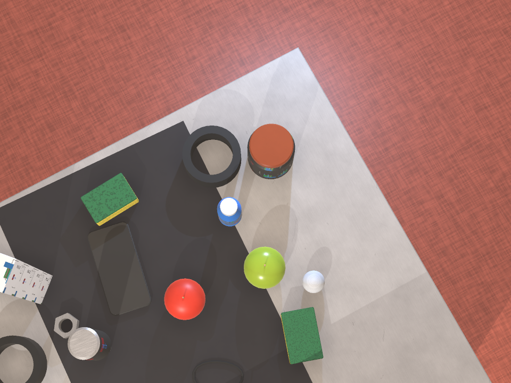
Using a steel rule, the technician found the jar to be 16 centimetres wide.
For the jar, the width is 16 centimetres.
